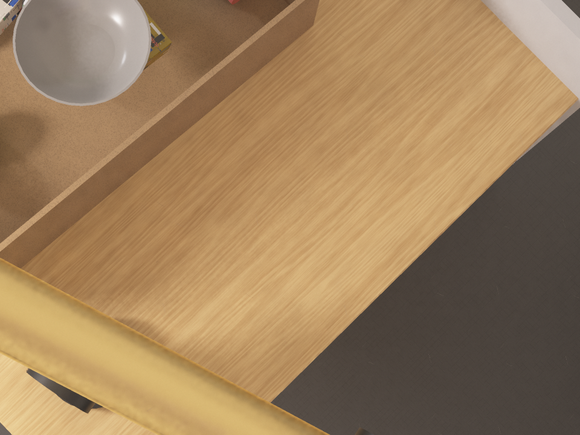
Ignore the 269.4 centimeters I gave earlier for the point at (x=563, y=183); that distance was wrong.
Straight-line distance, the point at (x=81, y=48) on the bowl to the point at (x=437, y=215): 51.6 centimeters.
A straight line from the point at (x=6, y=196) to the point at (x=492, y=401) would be 104.1 centimeters long.
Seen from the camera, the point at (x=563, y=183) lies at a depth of 242 centimeters.
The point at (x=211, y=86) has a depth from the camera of 162.3 centimeters.
